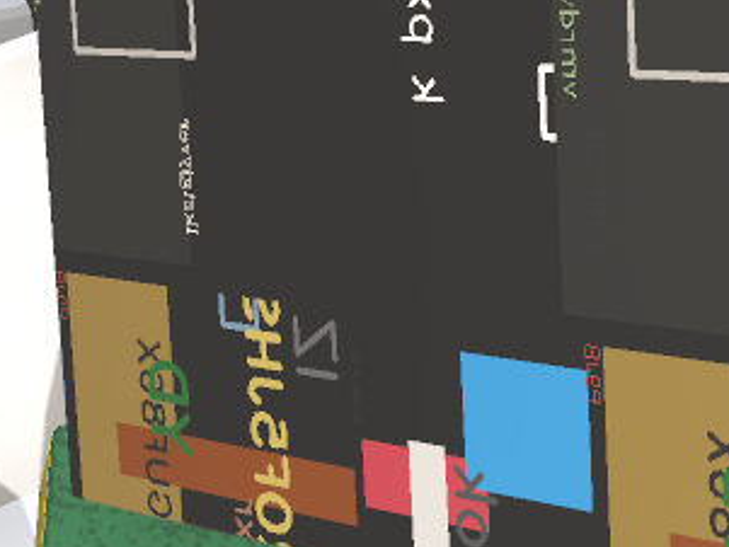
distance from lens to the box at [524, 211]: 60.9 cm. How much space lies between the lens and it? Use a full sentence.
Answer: The camera sees the box at [524, 211] at a depth of 60.9 cm.
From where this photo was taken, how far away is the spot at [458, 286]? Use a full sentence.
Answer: The z-distance from the camera to the spot at [458, 286] is 62.9 cm.
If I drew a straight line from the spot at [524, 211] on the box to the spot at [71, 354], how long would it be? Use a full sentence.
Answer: Going straight from the spot at [524, 211] on the box to the spot at [71, 354] covers 19 cm.
